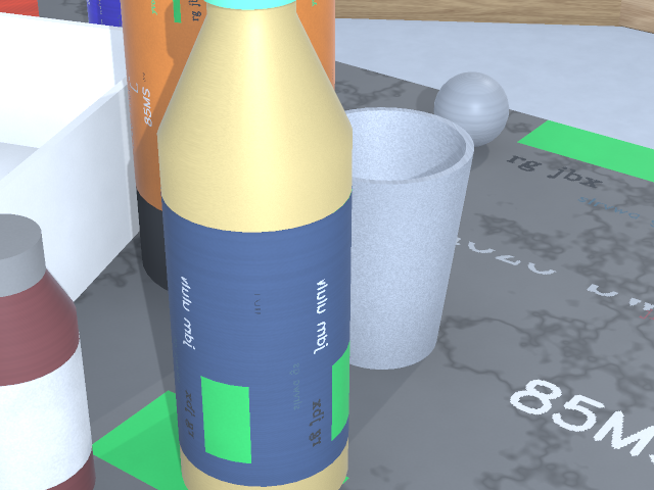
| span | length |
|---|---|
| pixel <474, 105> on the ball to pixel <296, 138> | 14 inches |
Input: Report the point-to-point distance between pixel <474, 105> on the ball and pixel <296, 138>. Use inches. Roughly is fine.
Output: It comes to 14 inches.
